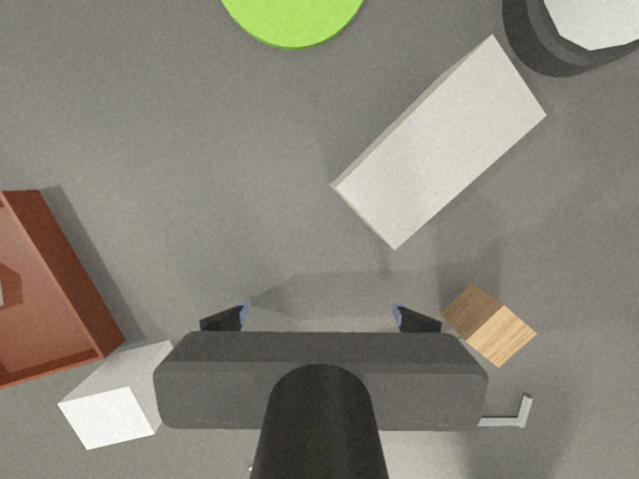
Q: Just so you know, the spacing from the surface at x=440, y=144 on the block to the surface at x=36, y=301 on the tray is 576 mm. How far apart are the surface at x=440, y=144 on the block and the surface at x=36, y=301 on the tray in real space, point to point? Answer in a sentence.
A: From the surface at x=440, y=144 on the block to the surface at x=36, y=301 on the tray it is 576 mm.
